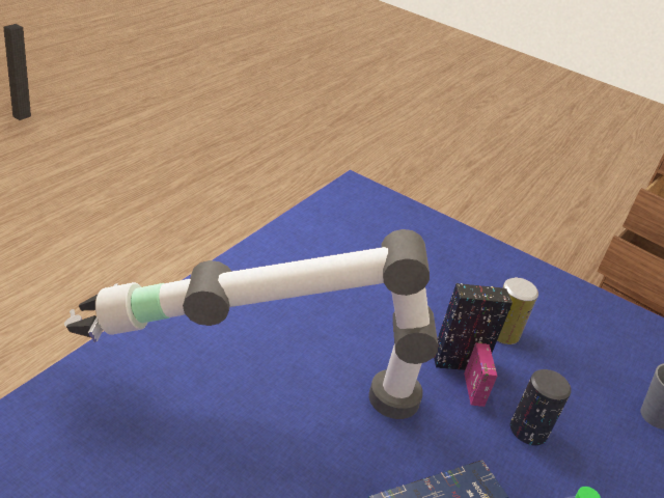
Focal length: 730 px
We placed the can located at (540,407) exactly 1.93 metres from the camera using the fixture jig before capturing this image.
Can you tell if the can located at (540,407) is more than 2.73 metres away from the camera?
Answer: nope
